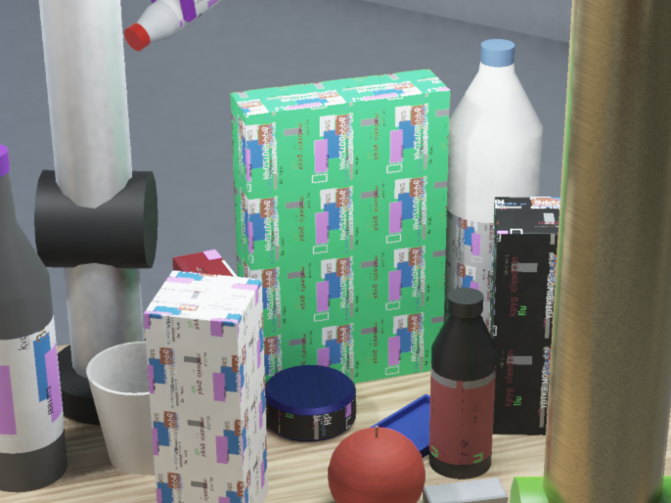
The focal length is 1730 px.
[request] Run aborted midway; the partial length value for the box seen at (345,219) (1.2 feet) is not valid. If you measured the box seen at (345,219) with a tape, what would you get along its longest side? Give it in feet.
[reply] 0.9
